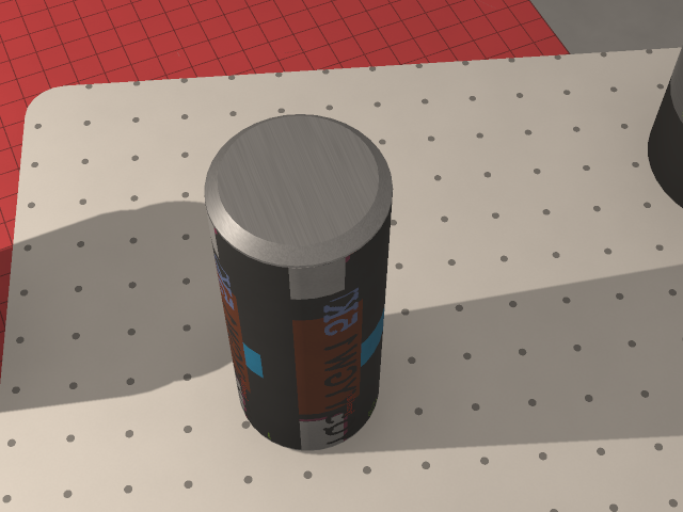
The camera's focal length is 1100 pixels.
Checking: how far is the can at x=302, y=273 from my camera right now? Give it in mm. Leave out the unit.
298
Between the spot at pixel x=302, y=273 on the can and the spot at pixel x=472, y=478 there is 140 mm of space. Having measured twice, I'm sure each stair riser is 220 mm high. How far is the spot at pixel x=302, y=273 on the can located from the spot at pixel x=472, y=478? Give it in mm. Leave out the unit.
140
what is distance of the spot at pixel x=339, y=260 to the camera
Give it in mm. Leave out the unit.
299
